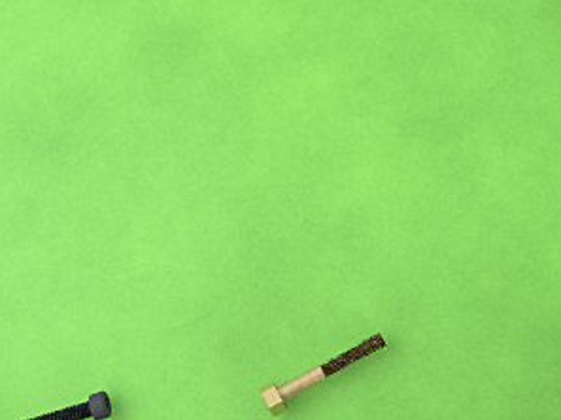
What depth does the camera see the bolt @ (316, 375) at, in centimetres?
30 cm
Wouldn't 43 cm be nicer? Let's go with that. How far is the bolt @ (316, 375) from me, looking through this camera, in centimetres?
30 cm
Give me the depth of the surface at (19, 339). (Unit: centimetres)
32 cm
